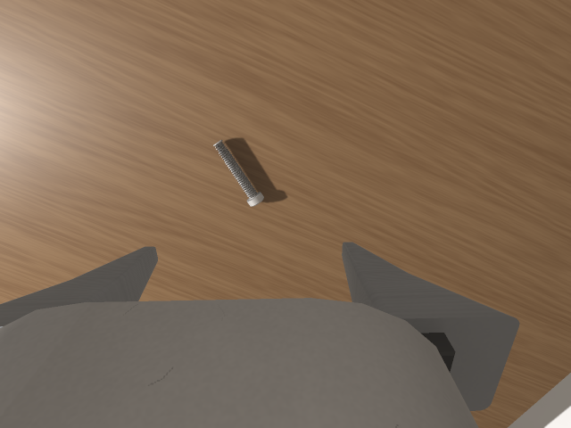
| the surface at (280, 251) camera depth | 0.269 m. |
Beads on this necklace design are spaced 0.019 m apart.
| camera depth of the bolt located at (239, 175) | 0.235 m. |
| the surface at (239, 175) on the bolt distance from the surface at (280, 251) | 0.073 m. |
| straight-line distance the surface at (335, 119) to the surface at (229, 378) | 0.208 m. |
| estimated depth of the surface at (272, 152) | 0.237 m. |
